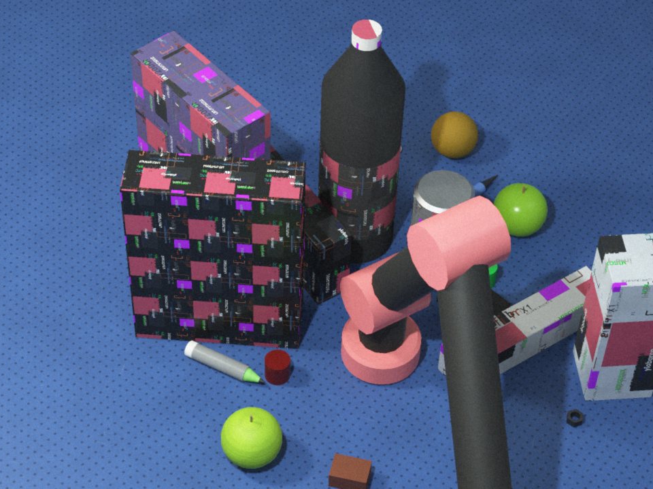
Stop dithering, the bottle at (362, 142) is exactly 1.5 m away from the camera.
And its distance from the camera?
The camera is 1.5 m from the bottle at (362, 142).
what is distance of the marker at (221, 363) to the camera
The depth is 1.52 m.
